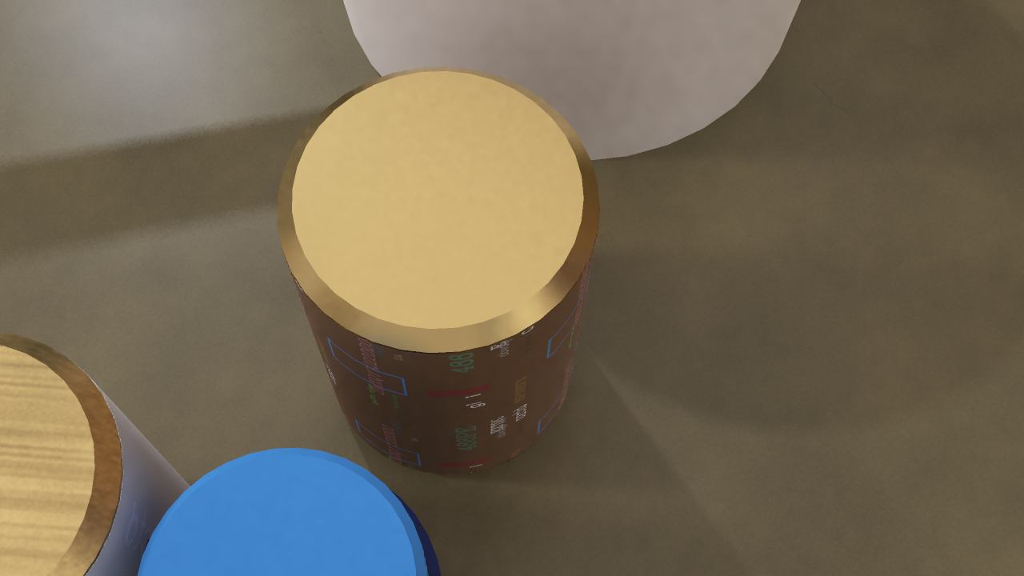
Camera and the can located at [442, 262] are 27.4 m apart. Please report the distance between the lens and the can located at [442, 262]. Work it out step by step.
27.4 m can't be right, so I'll go by the picture.
Actual span ~ 7.1 cm
Opposite edges: (308, 319), (599, 212)
Apparent span = sqrt((599 - 308)**2 + (319 - 212)**2) = 310 px
Focal length ~ 1190 px
Depth = focal length * actual span / apparent span = 1190 * 7.1 / 310 = 27.3 cm
